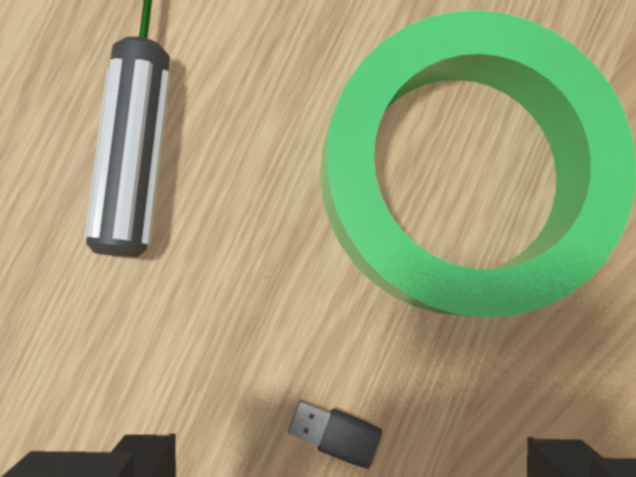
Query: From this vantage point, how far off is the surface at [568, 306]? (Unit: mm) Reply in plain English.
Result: I'd say 223 millimetres.
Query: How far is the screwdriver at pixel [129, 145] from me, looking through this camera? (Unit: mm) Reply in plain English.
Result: Estimated at 191 millimetres.
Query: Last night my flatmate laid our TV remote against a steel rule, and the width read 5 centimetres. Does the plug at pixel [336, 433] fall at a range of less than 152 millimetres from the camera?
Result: no
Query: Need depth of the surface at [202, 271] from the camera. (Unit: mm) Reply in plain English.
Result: About 210 millimetres from the camera.
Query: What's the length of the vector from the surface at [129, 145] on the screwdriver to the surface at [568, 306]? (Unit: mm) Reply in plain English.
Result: They're about 173 millimetres apart.
